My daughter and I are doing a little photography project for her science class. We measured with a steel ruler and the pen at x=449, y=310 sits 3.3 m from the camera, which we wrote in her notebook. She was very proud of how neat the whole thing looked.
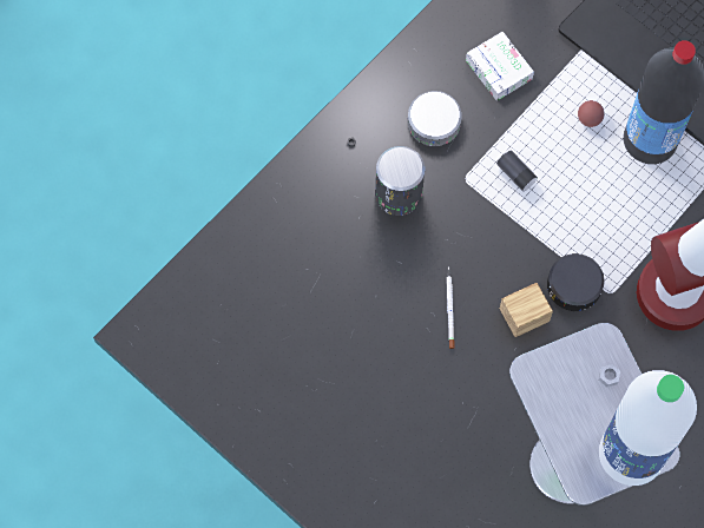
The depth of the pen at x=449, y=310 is 3.3 m.
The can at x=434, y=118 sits 3.4 m from the camera.
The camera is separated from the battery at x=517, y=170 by 3.4 m.
